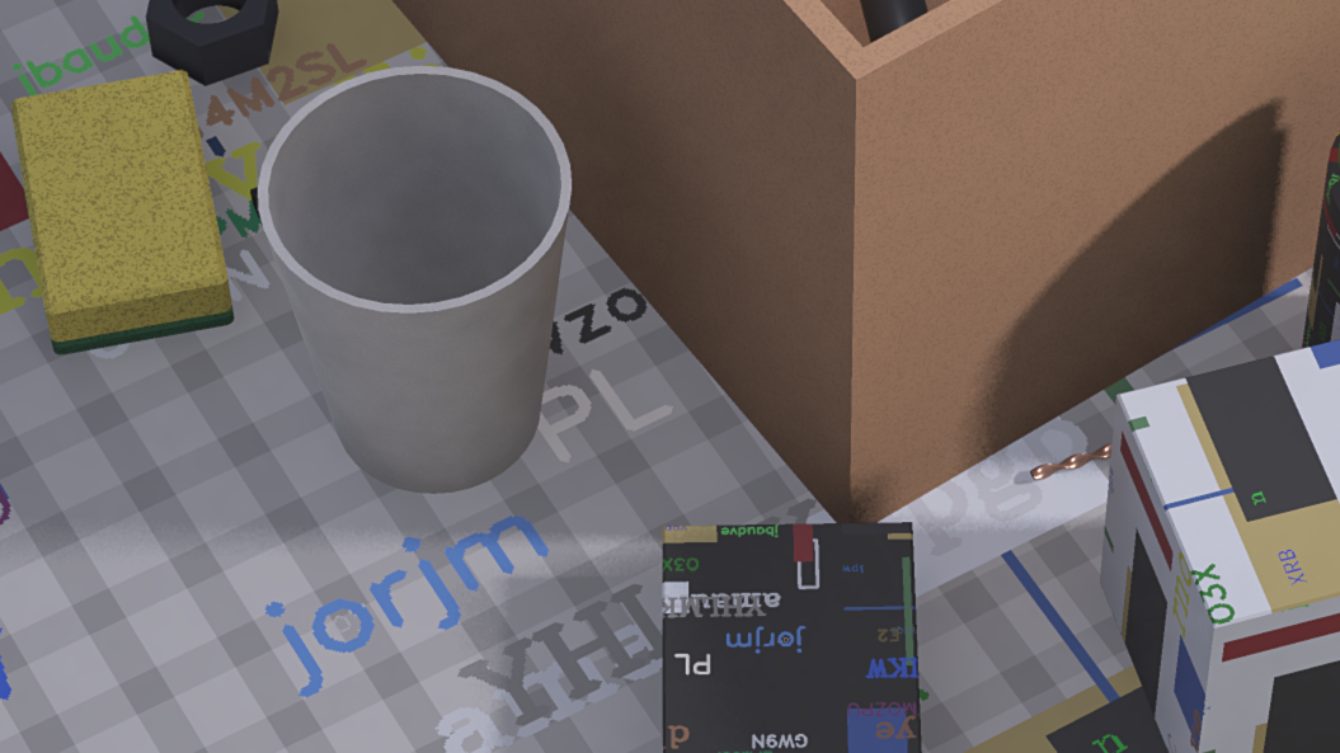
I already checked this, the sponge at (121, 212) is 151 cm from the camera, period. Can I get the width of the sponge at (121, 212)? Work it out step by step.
Depth ≈ 151.0 cm (your figure)
Opposite edges: (31, 228), (211, 196)
Apparent size = √((211 - 31)² + (228 - 196)²) = 183 px
Focal length ≈ 4840 px
Physical size = depth · apparent size / focal length = 151.0 · 183 / 4840 = 5.7 cm
